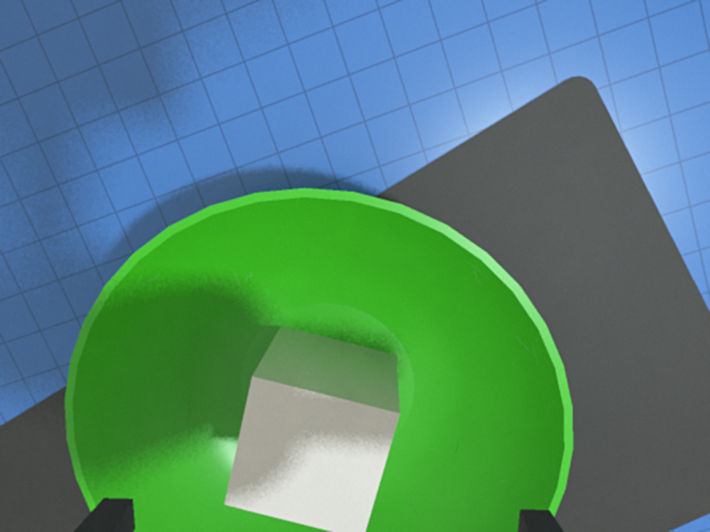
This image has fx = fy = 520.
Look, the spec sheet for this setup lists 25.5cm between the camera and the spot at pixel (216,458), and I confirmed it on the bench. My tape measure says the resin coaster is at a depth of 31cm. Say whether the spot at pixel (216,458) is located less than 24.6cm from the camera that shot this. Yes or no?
no
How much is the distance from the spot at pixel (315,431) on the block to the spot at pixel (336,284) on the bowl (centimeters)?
roughly 7cm
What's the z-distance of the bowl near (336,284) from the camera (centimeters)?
roughly 24cm
